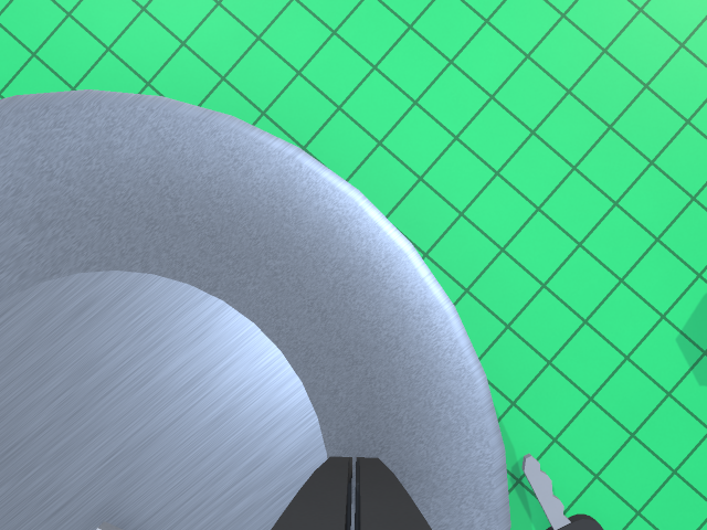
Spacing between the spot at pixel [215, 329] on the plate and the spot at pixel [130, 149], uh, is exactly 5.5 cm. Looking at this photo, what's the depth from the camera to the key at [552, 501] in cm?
The depth is 15.5 cm.
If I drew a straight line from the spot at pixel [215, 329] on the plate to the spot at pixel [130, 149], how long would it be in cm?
It comes to 5.5 cm.
